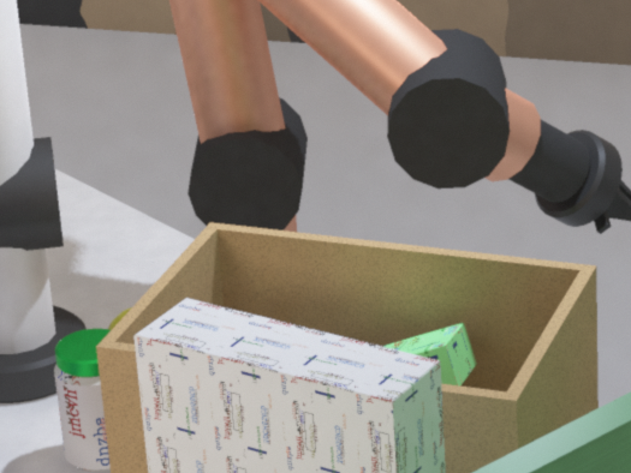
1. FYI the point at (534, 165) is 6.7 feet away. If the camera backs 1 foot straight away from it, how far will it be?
7.7 feet
